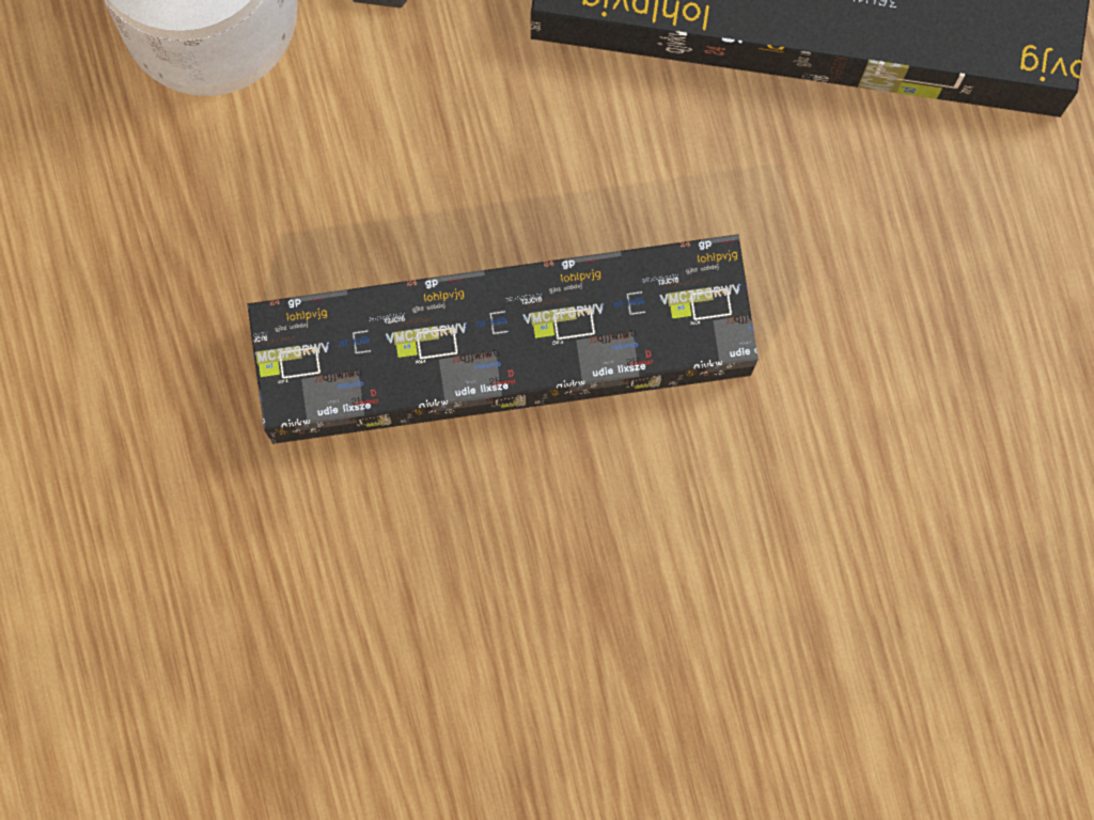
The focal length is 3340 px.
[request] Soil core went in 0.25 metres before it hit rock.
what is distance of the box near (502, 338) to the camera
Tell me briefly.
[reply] It's roughly 1.21 metres from the lens.
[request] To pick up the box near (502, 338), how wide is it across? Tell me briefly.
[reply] I'd estimate 0.05 metres.
